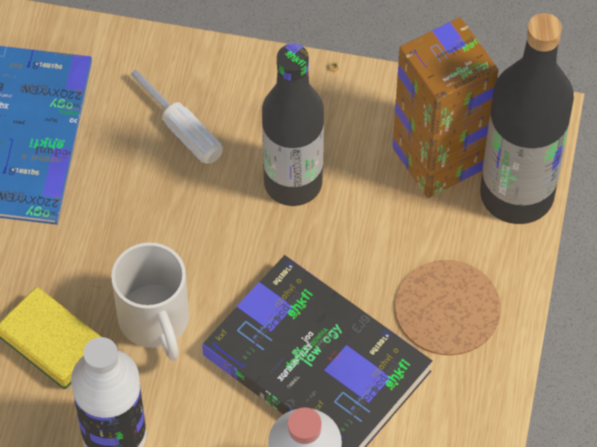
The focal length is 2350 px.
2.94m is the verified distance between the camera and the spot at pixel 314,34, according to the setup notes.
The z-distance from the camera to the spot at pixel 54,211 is 2.1m.
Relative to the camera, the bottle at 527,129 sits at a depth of 1.96m.
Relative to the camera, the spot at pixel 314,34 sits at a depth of 2.94m.
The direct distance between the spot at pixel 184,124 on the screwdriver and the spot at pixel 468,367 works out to 0.34m.
